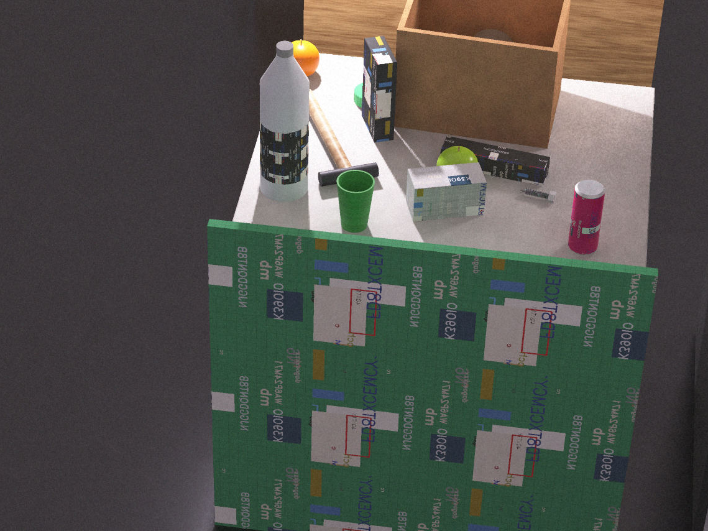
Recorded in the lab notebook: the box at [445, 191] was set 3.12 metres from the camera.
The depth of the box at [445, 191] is 3.12 metres.
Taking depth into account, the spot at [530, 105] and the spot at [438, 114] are 0.16 metres apart.
